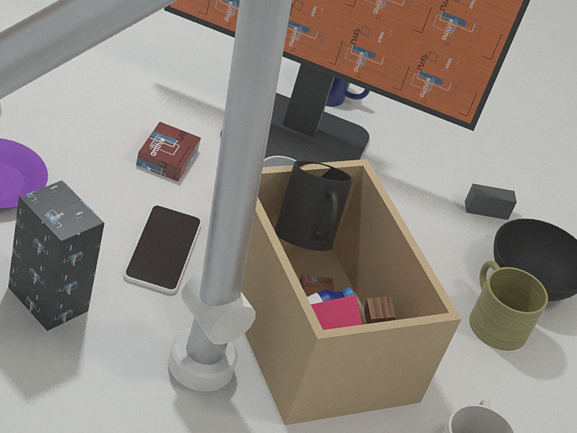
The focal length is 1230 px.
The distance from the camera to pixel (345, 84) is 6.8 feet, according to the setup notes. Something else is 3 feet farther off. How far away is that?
9.8 feet
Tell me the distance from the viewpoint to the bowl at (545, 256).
6.3 feet
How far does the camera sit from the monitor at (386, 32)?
6 feet
